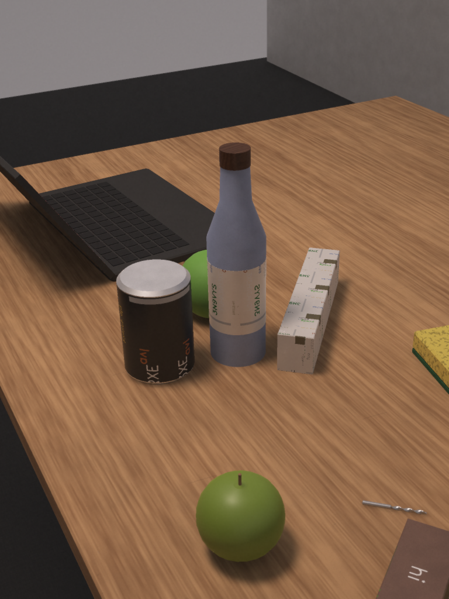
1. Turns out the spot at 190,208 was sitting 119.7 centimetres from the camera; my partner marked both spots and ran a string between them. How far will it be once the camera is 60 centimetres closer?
59.7 centimetres
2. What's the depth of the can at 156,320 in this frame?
80.4 centimetres
